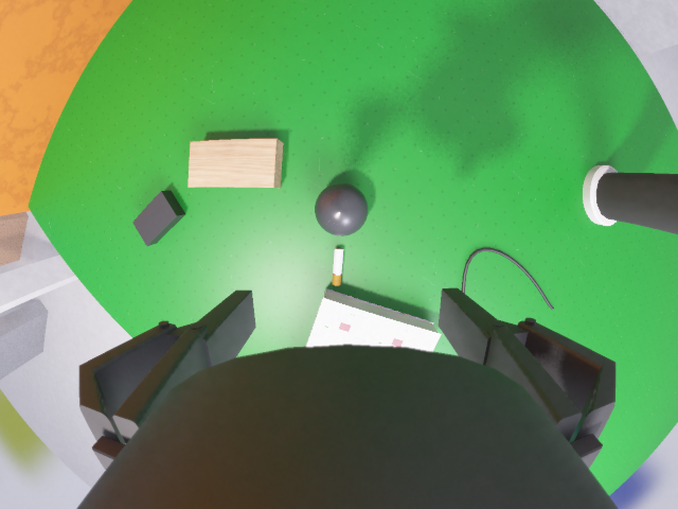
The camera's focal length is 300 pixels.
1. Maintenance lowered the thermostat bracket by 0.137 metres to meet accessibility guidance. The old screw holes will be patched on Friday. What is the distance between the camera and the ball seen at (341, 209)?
0.284 metres
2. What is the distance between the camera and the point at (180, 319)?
0.378 metres
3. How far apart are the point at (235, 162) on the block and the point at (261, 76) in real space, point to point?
0.118 metres
